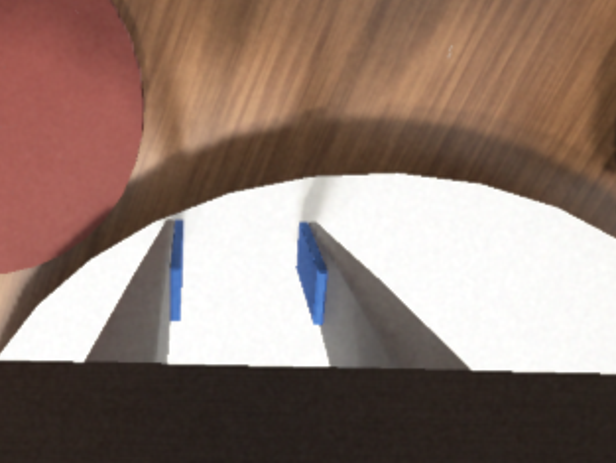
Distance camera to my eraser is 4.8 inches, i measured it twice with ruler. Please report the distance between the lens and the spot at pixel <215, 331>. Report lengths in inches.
approx. 6 inches
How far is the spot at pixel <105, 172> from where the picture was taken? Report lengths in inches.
approx. 6 inches
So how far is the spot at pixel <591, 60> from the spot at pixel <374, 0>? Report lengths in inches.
approx. 2 inches
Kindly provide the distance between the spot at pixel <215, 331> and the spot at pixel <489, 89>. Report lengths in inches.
approx. 4 inches
